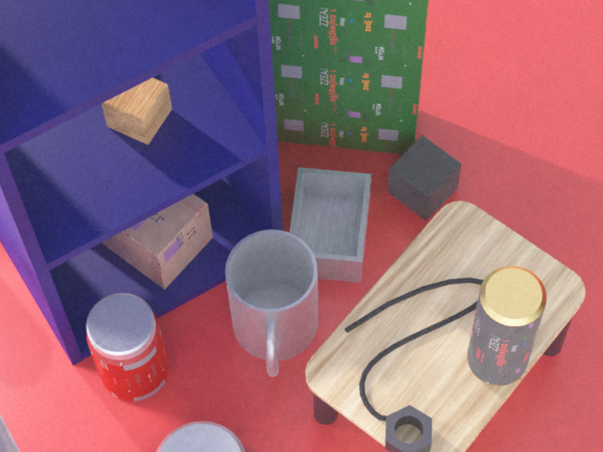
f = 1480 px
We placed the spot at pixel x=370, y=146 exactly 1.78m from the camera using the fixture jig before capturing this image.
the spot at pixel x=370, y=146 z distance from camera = 1.78m
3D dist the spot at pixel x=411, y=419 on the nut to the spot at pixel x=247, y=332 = 0.24m
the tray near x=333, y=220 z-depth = 1.74m
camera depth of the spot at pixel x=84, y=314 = 1.68m
